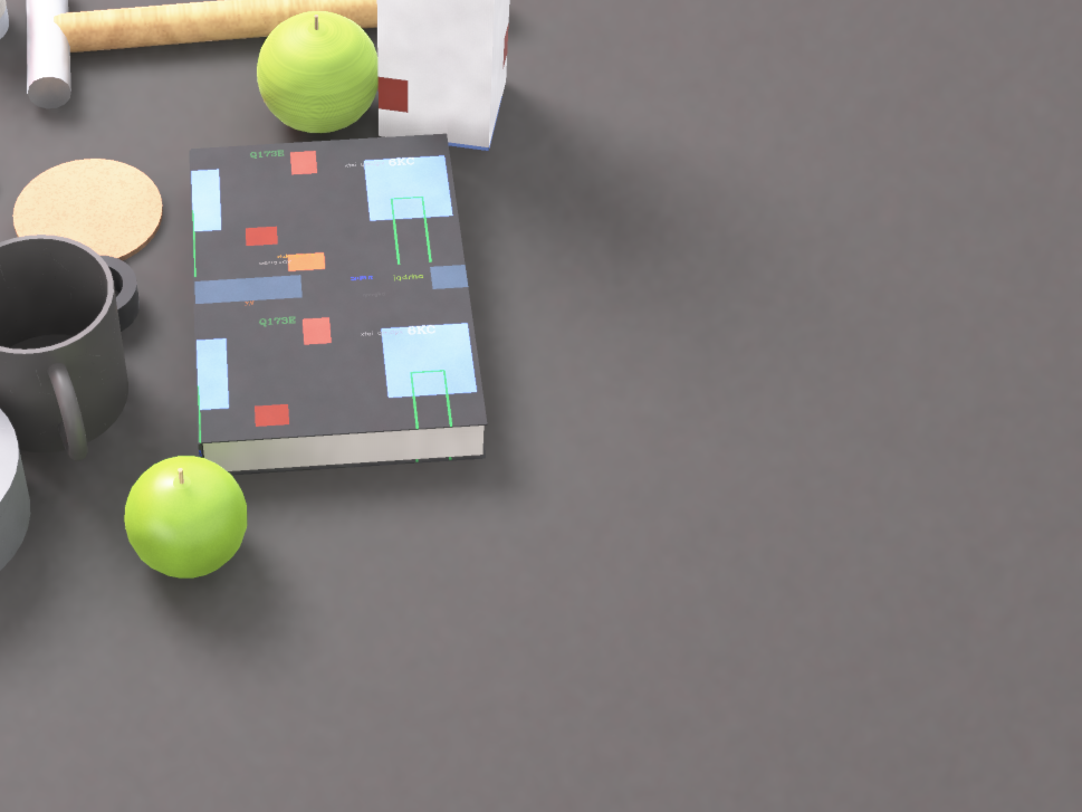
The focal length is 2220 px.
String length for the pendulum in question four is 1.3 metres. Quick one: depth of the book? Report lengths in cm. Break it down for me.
Actual size ≈ 15.4 cm
Endpoints: (194, 312), (469, 296)
Size in the image = √((469 - 194)² + (312 - 296)²) = 275 px
Distance = focal length × actual size / size in the image = 2220 × 15.4 / 275 = 124.3 cm
